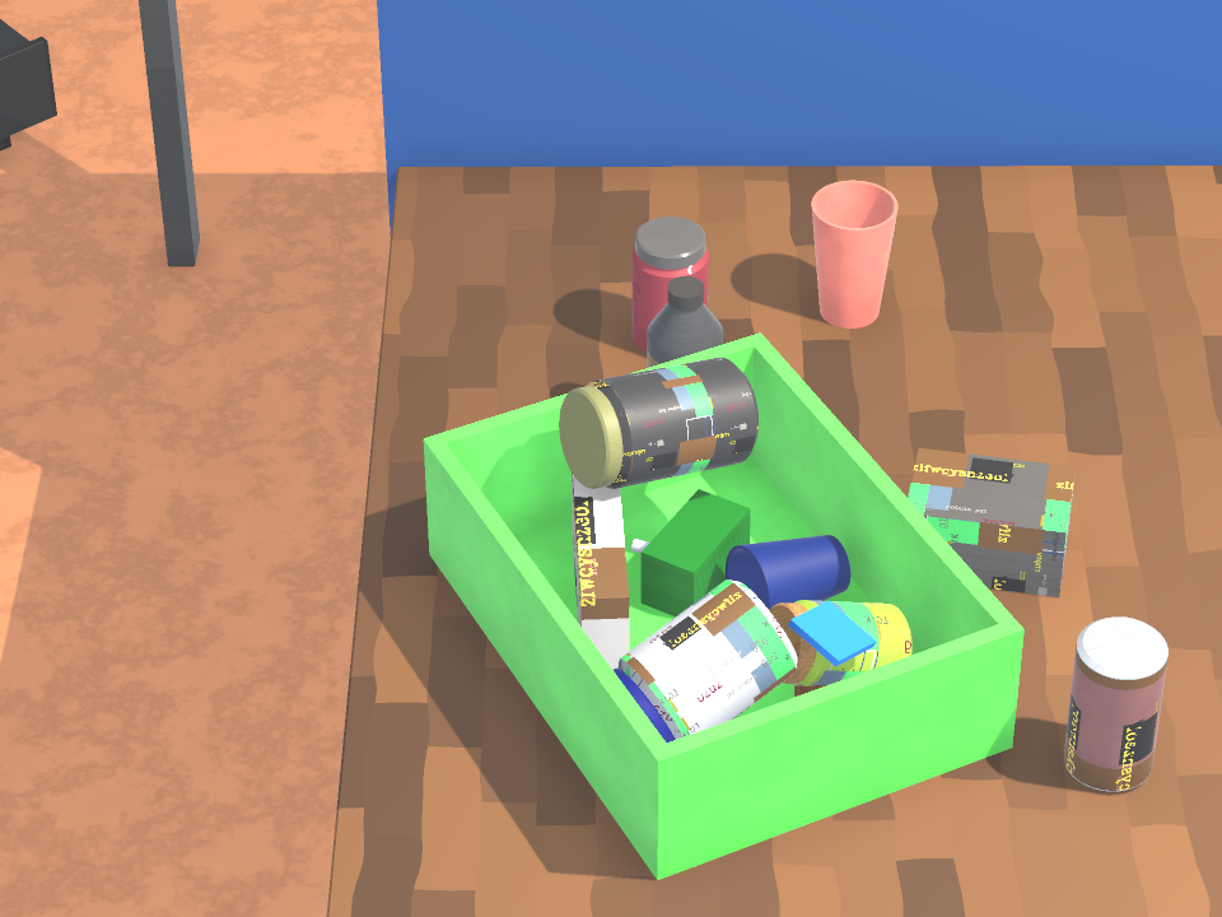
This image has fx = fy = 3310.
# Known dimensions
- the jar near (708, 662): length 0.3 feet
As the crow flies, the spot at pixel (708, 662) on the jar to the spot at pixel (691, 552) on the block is 0.5 feet.
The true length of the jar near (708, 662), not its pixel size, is 0.3 feet.
